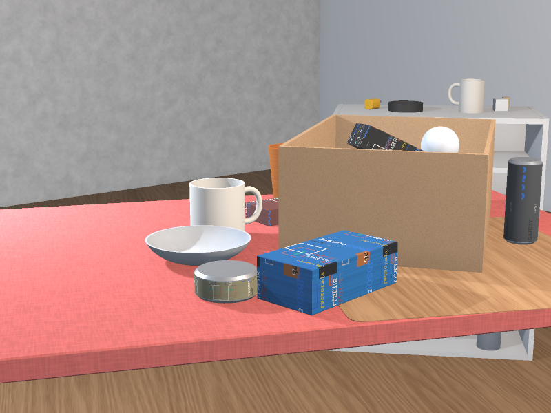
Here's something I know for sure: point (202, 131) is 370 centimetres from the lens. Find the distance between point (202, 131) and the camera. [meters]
3.7 meters.
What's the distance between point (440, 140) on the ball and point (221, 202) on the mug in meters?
0.293 meters.
